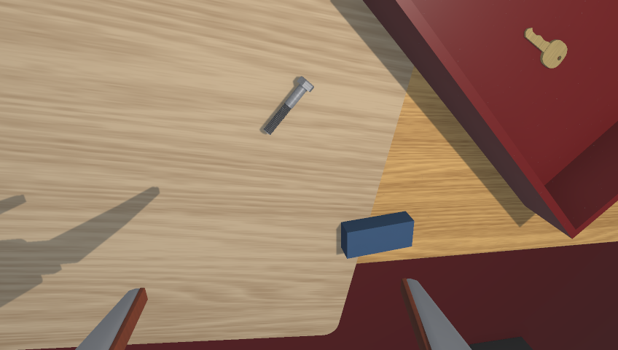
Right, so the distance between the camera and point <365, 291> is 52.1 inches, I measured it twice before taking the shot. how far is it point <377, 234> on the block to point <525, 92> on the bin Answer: 7 inches
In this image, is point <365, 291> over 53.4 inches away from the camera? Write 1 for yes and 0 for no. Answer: 0
